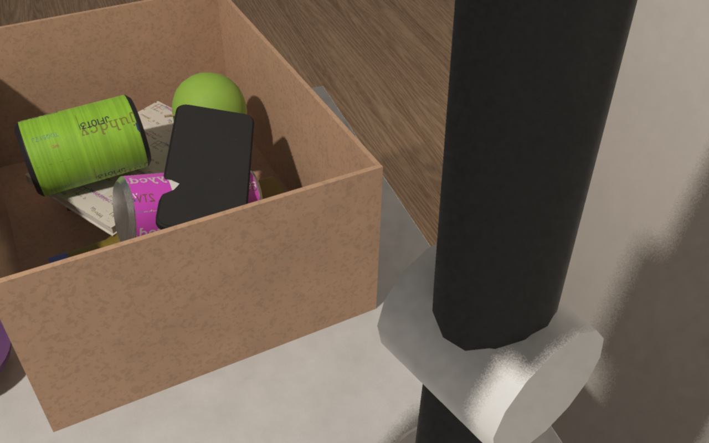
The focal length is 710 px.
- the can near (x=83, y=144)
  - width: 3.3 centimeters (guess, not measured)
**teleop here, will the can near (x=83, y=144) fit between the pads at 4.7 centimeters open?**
no

